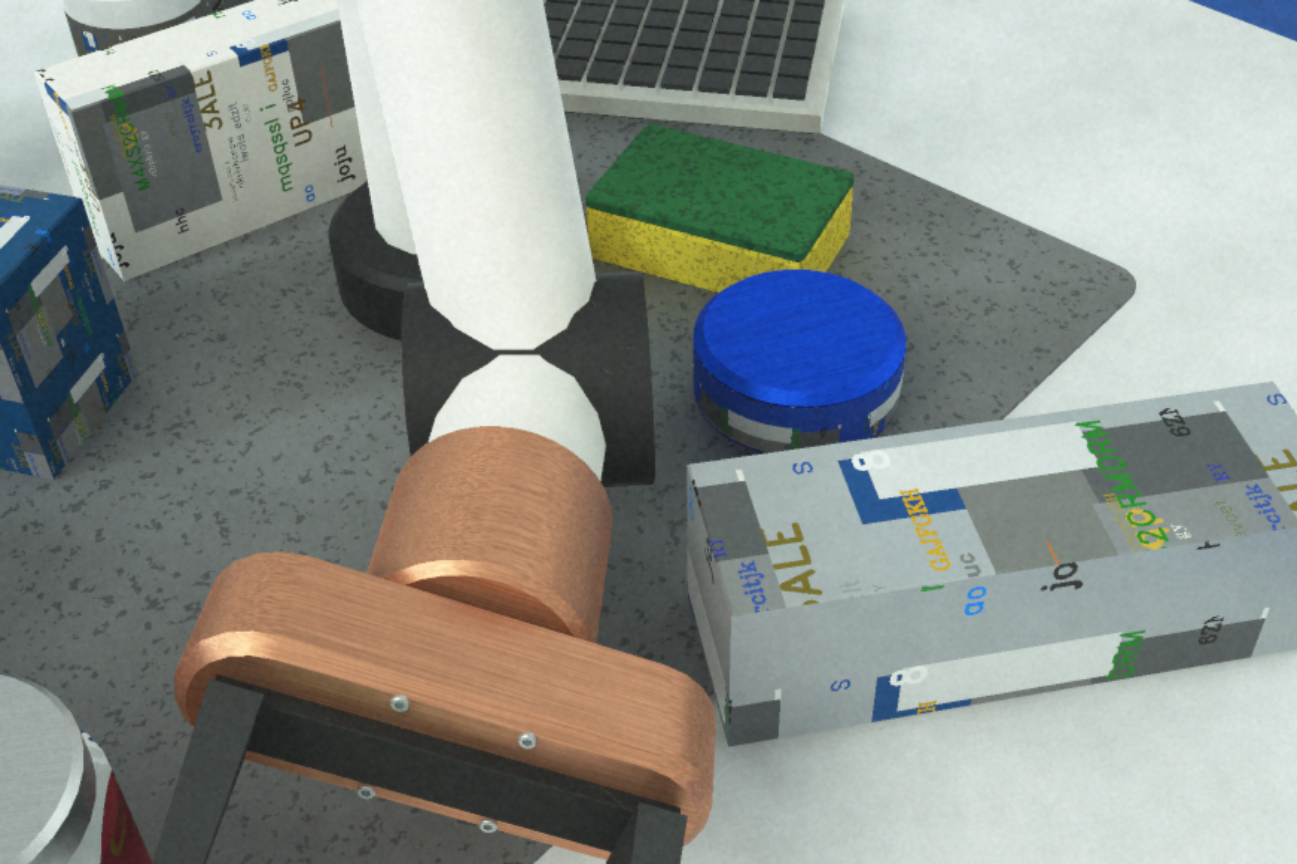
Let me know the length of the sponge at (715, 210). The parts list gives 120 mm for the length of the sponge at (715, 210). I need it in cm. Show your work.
True size ≈ 12.0 cm (your figure)
Answer: 12.0 cm
